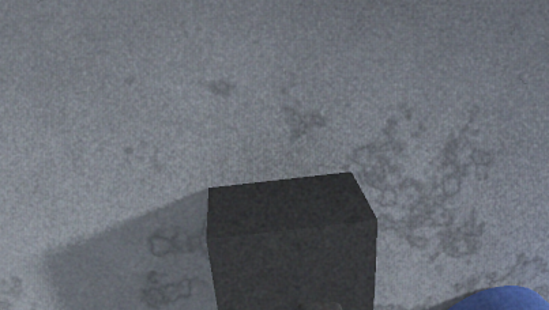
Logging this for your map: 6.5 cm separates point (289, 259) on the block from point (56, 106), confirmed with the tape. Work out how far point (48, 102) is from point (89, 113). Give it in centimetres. 1
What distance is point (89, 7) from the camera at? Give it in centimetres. 10.7
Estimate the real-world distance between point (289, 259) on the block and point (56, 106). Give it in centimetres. 6.5
